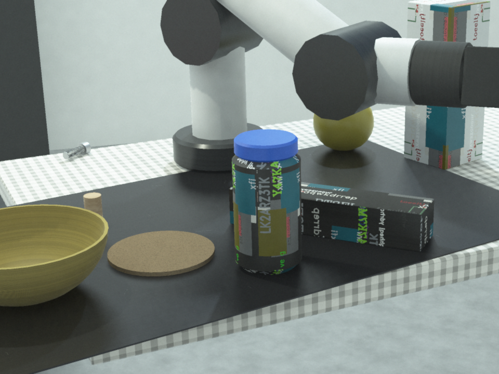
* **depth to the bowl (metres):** 0.868
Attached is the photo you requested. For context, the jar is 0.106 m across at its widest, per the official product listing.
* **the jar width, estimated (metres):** 0.106
